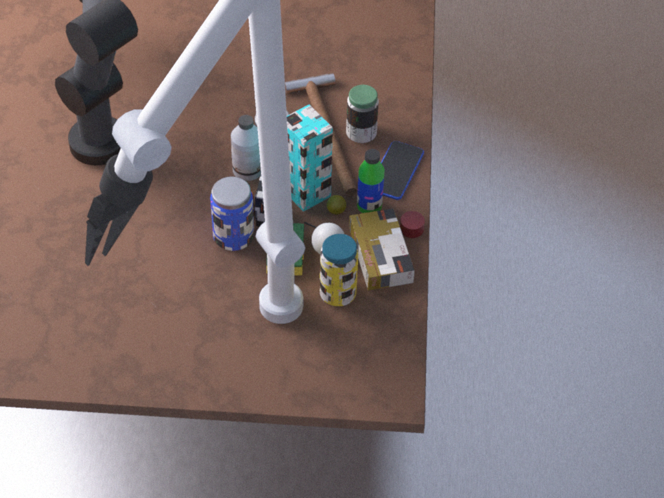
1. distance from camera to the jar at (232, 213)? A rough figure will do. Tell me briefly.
The depth is 2.7 m.
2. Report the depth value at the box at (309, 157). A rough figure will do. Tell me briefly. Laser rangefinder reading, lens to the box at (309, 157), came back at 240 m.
240 m can't be right. It looks like about 2.8 m.
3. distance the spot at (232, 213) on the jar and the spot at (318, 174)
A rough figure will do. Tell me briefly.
Just about 0.2 m.
